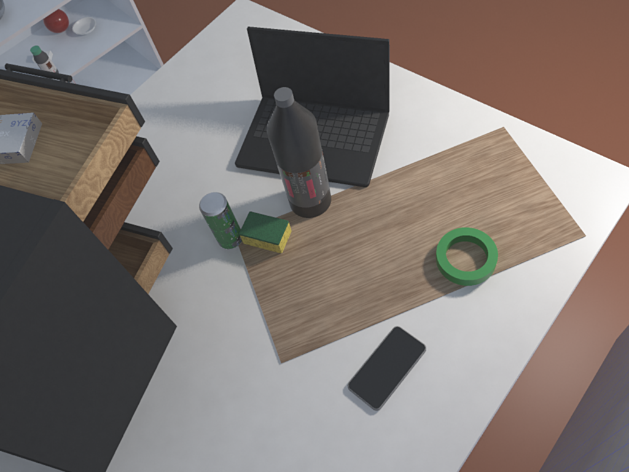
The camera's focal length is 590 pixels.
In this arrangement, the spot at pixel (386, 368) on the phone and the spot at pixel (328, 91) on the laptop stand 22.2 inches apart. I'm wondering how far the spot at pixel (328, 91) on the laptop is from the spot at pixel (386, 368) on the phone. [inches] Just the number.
22.2
